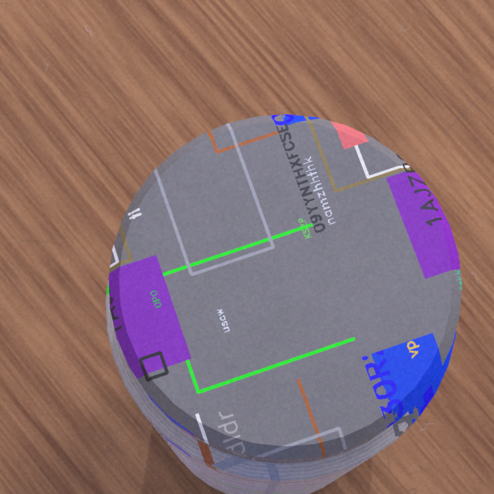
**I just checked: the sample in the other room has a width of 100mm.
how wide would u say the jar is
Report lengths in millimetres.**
65

